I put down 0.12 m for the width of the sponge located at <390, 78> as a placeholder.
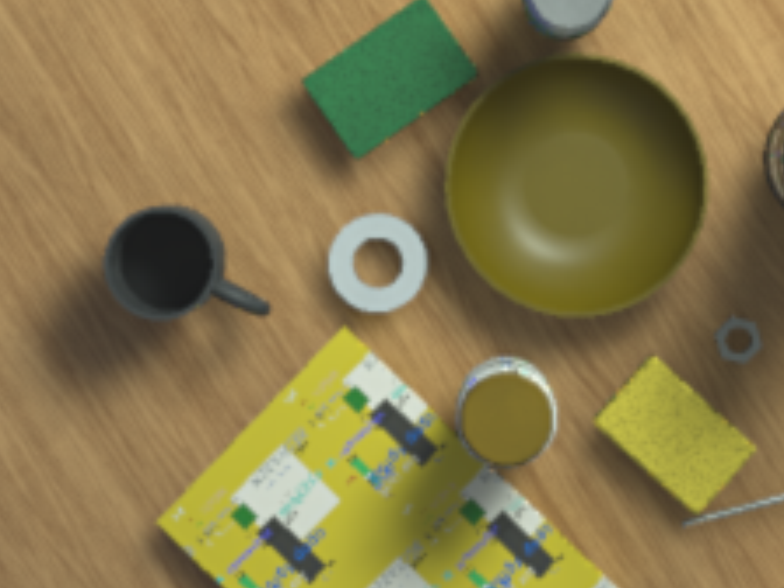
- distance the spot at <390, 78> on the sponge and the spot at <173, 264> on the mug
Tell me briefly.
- Roughly 0.18 m in a straight line.
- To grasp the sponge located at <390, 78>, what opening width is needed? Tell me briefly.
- The sponge located at <390, 78>: about 0.06 m.
